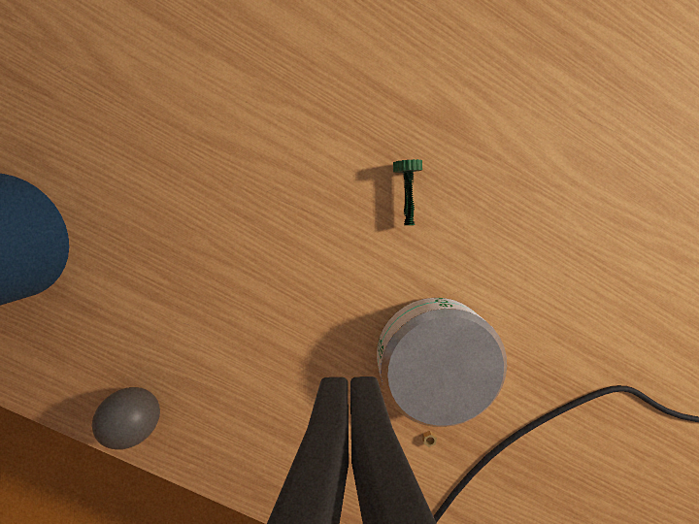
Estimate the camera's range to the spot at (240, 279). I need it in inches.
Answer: 9.6 inches
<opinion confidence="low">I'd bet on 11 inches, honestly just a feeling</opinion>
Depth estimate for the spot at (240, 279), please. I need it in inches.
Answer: 9.6 inches
